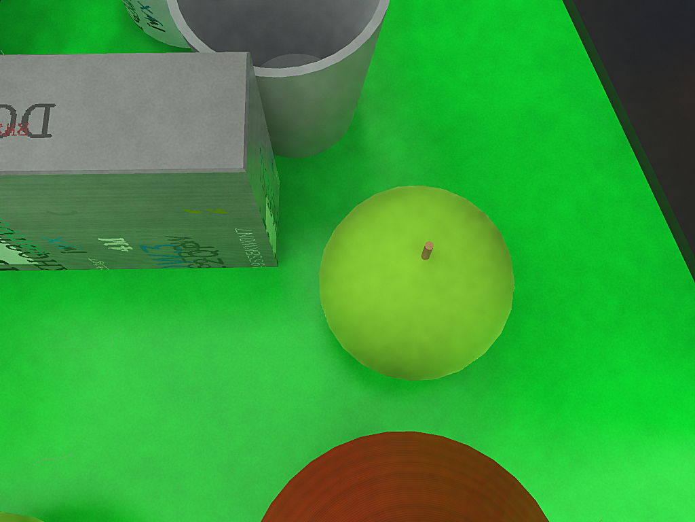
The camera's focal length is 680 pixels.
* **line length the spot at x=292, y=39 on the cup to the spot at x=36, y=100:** 12.4 cm
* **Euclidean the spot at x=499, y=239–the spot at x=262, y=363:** 10 cm
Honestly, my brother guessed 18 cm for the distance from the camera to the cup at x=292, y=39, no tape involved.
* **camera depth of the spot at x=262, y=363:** 25.4 cm
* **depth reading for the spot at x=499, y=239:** 21.6 cm
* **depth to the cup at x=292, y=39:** 28 cm
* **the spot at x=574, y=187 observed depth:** 27.5 cm
